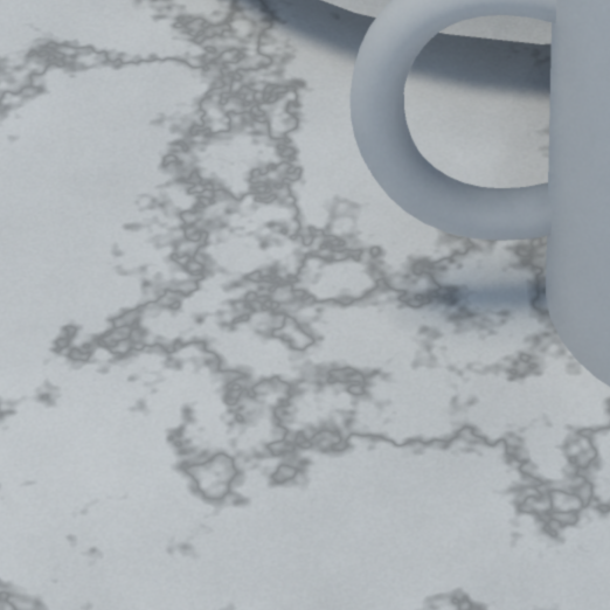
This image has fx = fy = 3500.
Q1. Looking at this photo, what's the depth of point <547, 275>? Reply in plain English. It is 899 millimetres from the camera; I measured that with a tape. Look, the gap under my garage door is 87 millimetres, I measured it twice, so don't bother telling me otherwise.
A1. 899 millimetres.

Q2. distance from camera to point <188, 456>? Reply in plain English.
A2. It's 872 millimetres away.

